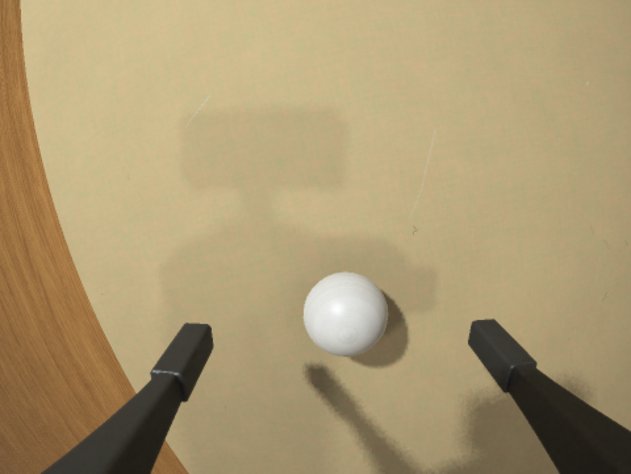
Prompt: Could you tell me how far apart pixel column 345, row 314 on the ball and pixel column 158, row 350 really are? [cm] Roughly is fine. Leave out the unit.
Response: 13

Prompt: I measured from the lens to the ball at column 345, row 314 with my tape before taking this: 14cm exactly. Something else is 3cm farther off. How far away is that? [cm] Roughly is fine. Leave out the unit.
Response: 17

